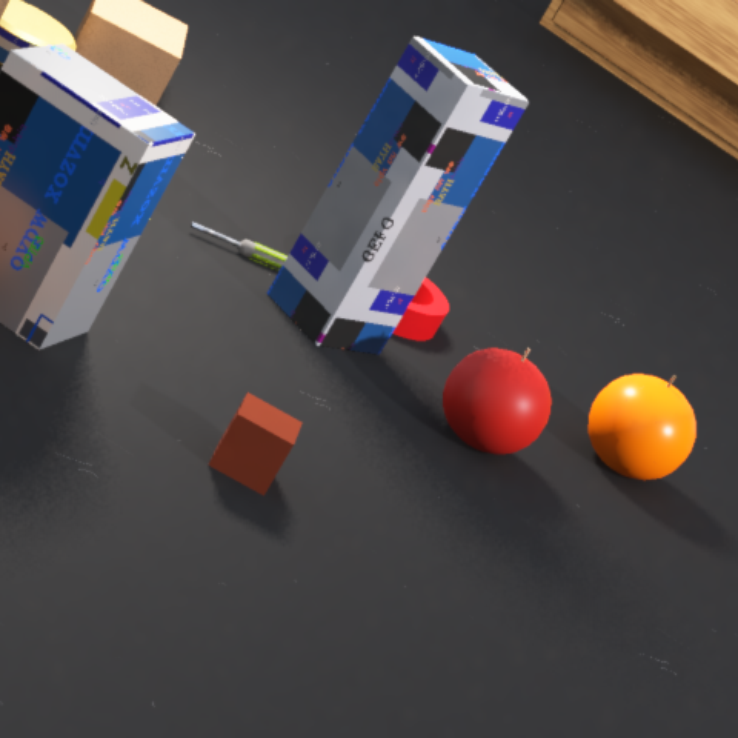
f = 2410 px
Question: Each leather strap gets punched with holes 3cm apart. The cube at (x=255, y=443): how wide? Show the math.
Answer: Distance ≈ 147.4 cm
Opposite edges: (228, 428), (283, 459)
Size in the image = √((283 − 228)² + (459 − 428)²) = 63 px
Actual size = distance × size in the image ÷ focal length = 147.4 × 63 ÷ 2410 = 3.9 cm
